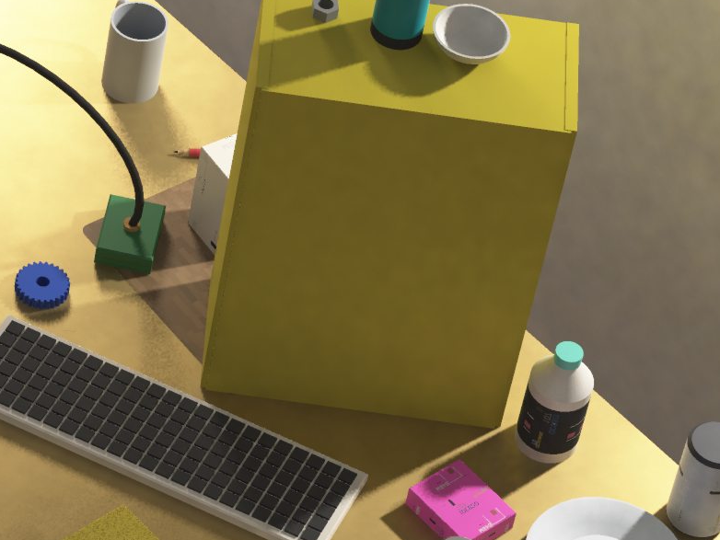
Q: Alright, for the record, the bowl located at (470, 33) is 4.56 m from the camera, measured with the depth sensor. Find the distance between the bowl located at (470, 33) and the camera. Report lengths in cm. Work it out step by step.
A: Distance from the camera ≈ 456.0 cm (given)
There's nothing to calculate: the depth is 456.0 cm.
